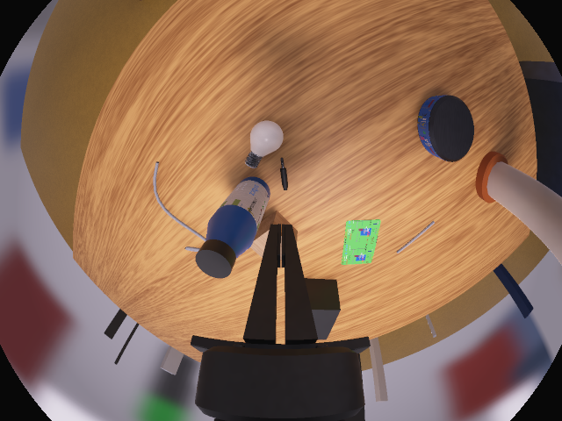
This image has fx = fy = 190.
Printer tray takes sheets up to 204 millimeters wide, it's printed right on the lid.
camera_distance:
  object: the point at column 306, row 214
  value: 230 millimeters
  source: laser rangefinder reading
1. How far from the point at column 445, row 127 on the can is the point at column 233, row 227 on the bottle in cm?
22.1 centimetres
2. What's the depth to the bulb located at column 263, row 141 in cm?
16.4 centimetres
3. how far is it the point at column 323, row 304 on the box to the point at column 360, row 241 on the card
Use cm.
9.9 centimetres
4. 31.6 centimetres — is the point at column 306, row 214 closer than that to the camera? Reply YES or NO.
YES
